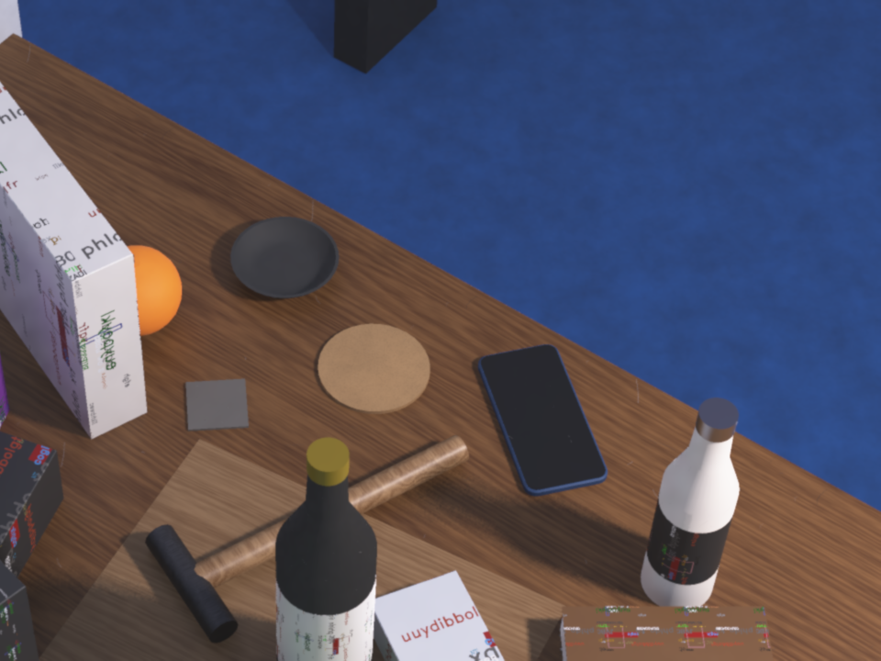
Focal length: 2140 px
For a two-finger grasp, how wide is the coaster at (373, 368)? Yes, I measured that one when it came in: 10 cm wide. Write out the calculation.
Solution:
True span ≈ 10.0 cm, as given
No estimate is needed, so the answer is 10.0 cm.
